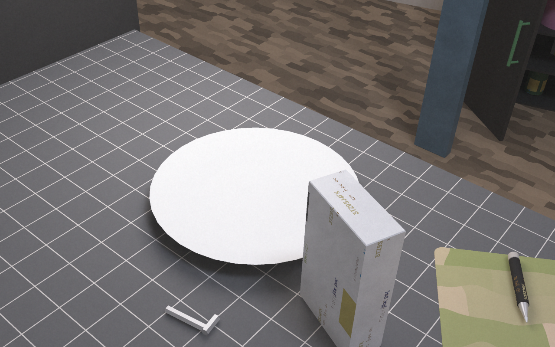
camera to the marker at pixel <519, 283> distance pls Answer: 25 inches
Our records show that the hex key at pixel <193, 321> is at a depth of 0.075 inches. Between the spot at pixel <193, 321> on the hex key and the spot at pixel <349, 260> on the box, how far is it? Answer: 7 inches
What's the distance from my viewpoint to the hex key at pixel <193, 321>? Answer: Roughly 23.3 inches. The 0.075 inches figure must have the wrong number or unit.
